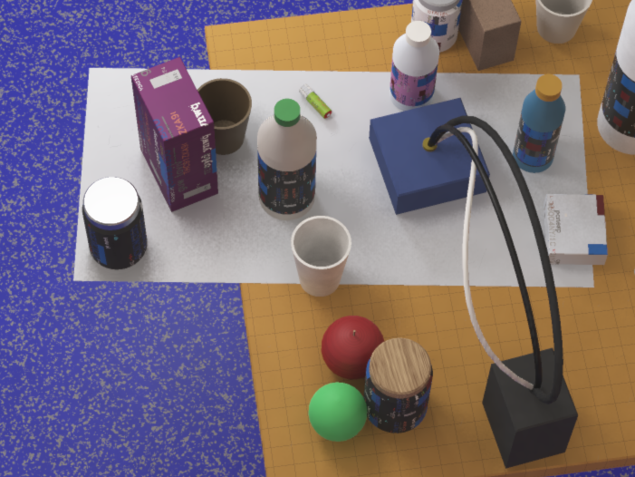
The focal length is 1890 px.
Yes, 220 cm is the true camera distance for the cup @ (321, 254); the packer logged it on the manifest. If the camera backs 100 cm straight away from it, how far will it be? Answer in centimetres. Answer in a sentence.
That comes to 320 cm.
